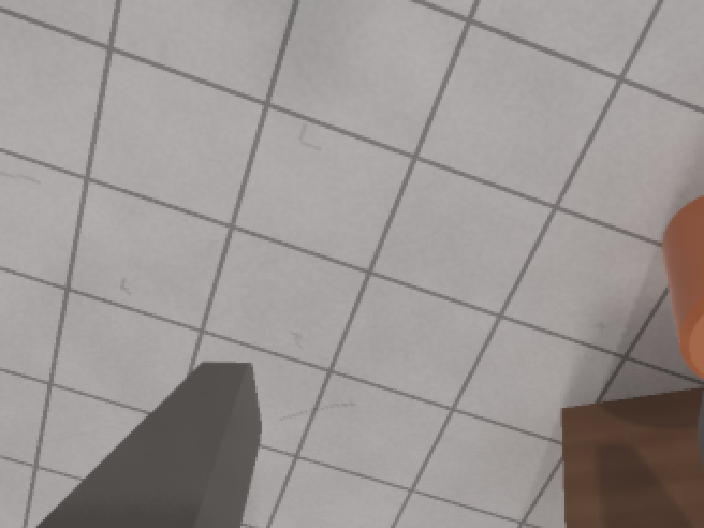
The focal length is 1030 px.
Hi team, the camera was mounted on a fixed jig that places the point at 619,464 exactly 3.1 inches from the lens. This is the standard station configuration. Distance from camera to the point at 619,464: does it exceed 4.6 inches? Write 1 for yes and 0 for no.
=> 0
